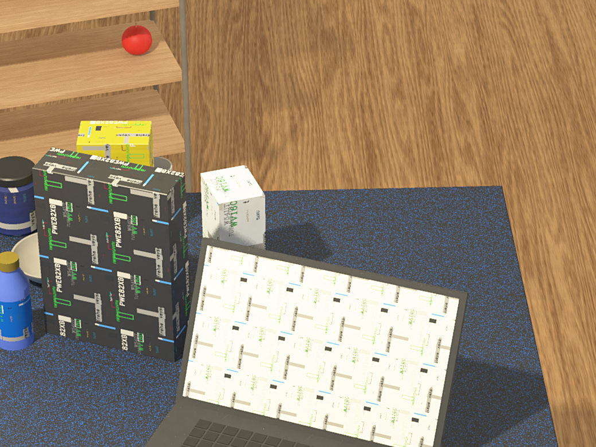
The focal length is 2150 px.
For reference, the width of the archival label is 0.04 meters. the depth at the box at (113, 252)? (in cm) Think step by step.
Real span: about 20.2 cm
Opposite edges: (39, 257), (187, 251)
Apparent span = sqrt((187 - 39)^2 + (257 - 251)^2) = 148 px
Distance from the camera = focal length * real span / apparent span = 2150 * 20.2 / 148 = 293.4 cm
